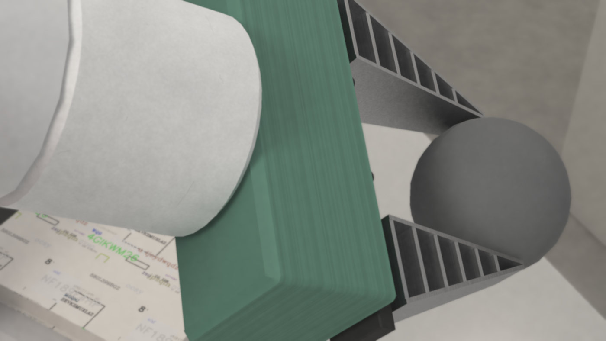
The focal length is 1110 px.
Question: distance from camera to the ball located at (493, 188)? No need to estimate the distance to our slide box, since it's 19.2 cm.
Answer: 37 cm

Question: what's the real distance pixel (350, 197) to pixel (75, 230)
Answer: 41.7 cm

